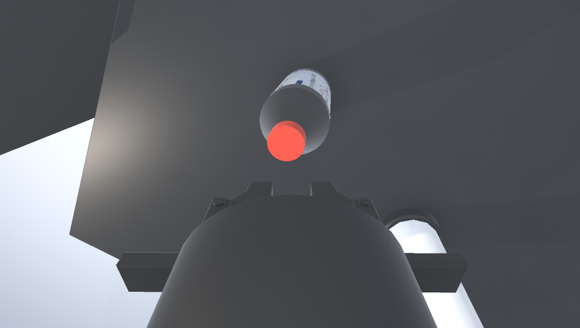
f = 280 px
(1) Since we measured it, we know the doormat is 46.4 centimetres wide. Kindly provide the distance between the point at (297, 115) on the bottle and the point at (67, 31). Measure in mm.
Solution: 676
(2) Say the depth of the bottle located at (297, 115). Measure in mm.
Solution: 233
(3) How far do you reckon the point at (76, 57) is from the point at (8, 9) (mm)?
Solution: 199
